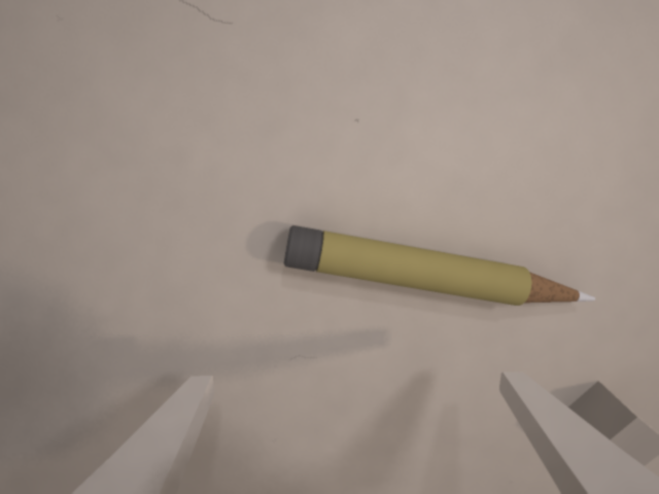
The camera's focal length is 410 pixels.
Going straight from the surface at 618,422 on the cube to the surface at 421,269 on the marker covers 11.4cm.
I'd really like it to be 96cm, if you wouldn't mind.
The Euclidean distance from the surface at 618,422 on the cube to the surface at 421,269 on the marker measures 11.4cm.
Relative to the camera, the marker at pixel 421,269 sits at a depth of 15.6cm.
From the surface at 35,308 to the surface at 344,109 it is 14.9cm.
